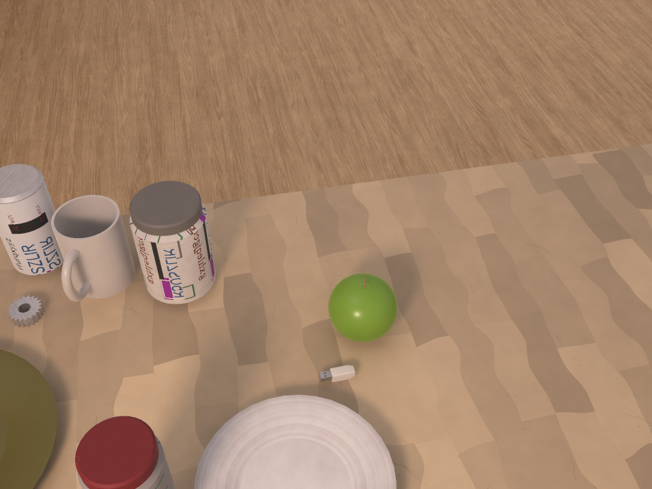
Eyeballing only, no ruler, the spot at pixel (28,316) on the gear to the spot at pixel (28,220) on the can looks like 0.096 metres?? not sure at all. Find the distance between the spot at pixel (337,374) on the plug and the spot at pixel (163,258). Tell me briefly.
They're about 0.22 metres apart.

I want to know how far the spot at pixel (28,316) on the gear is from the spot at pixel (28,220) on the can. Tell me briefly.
It's about 0.105 metres.

